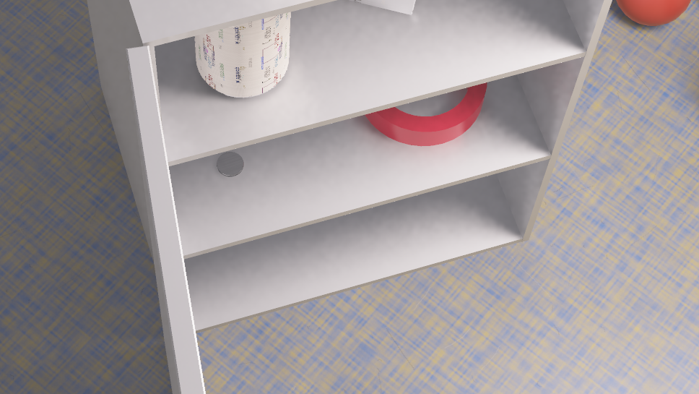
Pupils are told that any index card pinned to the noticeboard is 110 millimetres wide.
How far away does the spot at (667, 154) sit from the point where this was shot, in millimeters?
1549 millimetres

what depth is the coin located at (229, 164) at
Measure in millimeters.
1331 millimetres

